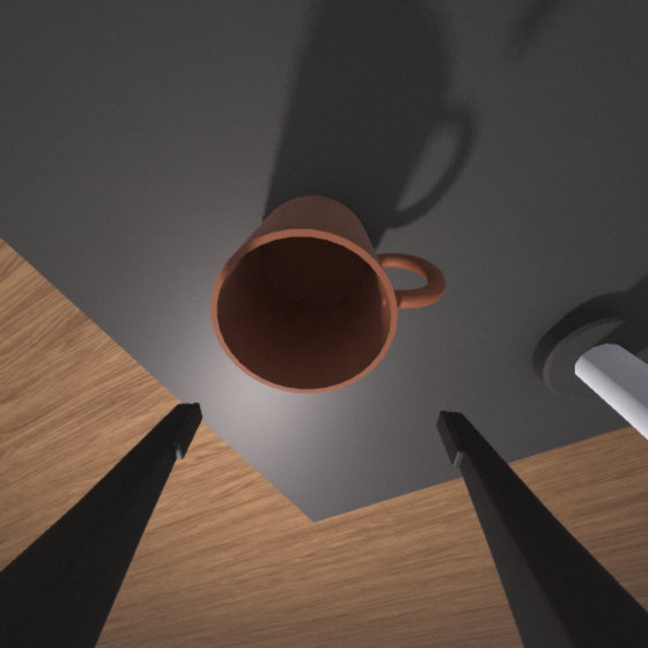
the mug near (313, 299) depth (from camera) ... 253 mm.
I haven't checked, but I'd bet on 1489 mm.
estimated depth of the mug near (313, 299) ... 253 mm.
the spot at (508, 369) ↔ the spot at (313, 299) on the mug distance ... 206 mm.
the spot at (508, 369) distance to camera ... 294 mm.
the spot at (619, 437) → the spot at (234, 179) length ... 1774 mm.
